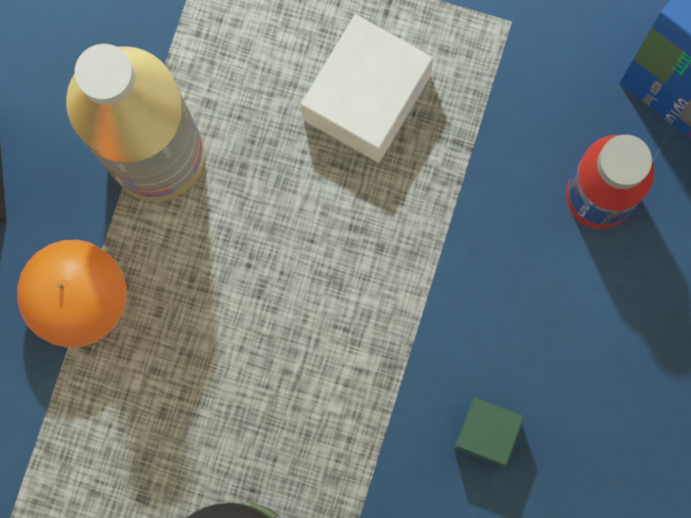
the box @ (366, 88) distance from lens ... 38.9 inches
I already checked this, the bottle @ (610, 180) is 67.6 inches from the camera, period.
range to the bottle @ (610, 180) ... 67.6 inches
